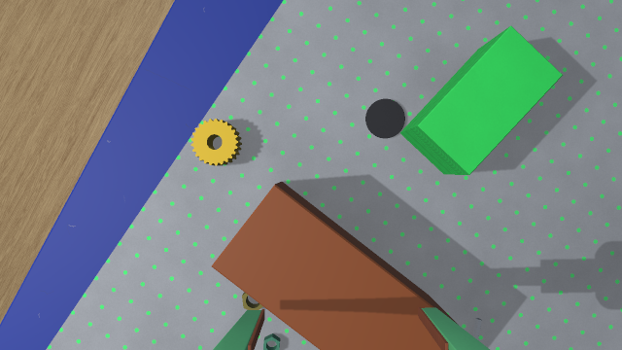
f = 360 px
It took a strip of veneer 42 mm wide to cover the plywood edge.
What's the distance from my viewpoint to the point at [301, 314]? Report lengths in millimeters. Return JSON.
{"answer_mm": 172}
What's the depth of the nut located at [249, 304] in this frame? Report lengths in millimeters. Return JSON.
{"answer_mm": 217}
